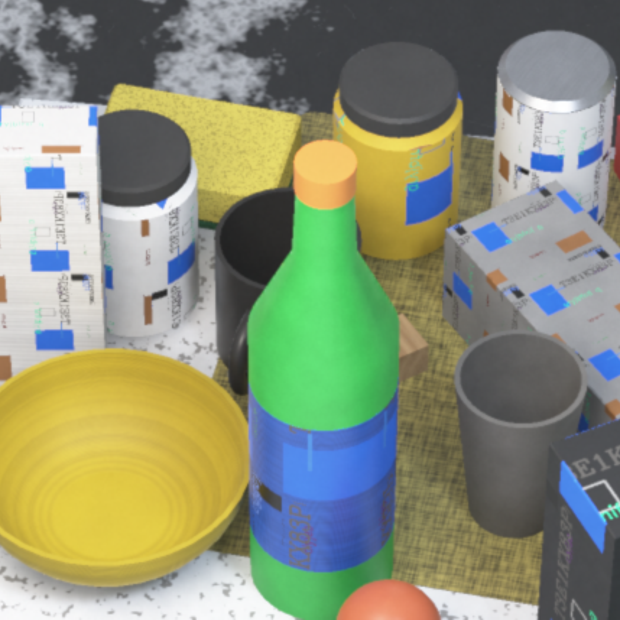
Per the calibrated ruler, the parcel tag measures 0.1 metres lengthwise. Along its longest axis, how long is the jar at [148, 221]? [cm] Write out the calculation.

Distance from the camera ≈ 230.8 cm
Edge pixels: (145, 110), (155, 333)
Size in pixels = √((155 − 145)² + (333 − 110)²) = 223 px
Focal length ≈ 4180 px
Real size = distance from the camera × size in pixels ÷ focal length = 230.8 × 223 ÷ 4180 = 12.3 cm
